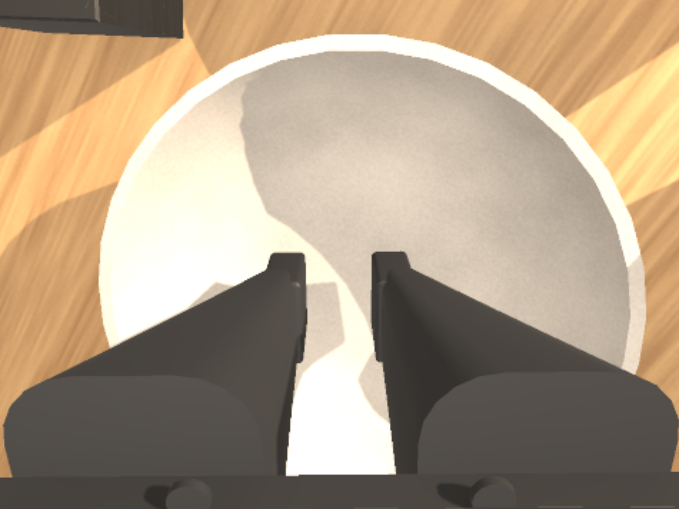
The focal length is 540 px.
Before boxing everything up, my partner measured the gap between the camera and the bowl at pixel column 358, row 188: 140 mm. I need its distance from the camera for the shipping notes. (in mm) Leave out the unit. 140
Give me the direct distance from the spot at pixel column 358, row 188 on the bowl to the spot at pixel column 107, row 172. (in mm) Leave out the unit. 73
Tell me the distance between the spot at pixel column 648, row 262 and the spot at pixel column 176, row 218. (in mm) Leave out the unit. 121
